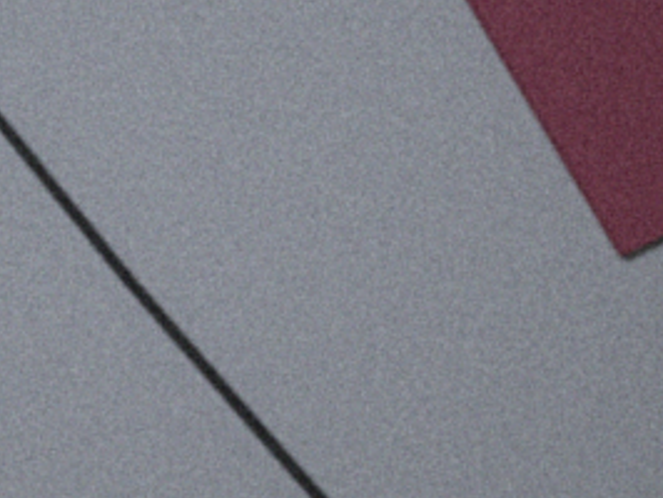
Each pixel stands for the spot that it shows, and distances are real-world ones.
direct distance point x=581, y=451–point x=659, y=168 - 7.9 cm.
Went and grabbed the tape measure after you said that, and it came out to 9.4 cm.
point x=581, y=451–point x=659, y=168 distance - 9.4 cm.
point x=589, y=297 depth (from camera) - 30.6 cm.
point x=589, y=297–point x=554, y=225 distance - 2.5 cm.
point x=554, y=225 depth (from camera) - 31.1 cm.
